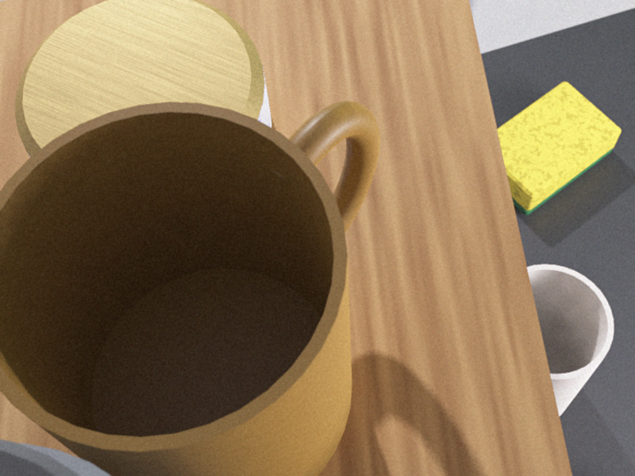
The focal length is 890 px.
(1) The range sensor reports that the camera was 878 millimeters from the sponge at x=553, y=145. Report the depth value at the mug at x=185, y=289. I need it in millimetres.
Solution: About 404 millimeters.
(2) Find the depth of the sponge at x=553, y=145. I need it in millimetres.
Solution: 878 millimeters.
